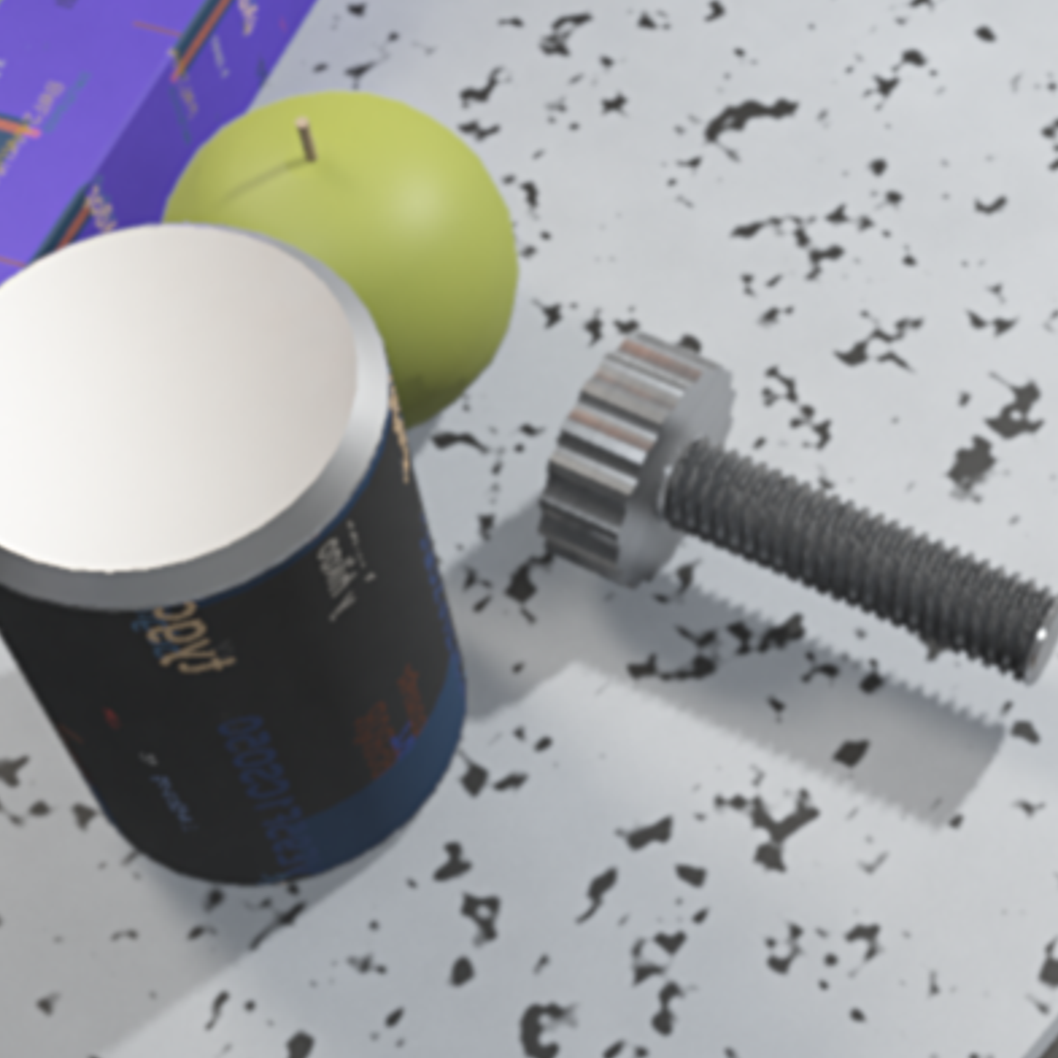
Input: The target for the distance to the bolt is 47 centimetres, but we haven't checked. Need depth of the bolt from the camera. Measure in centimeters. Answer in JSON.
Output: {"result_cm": 44.5}
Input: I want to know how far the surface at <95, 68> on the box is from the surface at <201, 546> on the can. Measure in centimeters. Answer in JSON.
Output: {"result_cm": 19}
